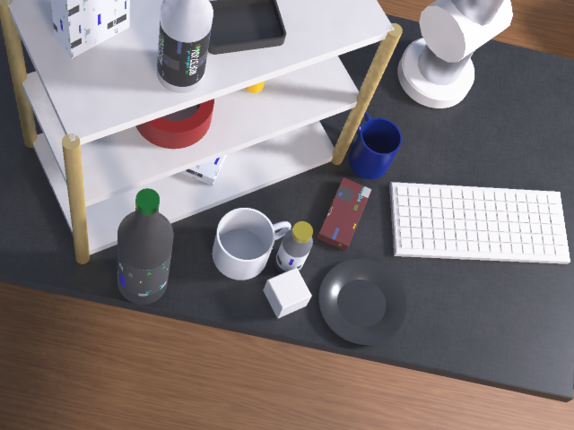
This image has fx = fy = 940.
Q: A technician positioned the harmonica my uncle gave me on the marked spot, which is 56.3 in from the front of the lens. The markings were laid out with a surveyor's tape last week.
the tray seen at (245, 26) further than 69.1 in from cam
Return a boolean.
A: False
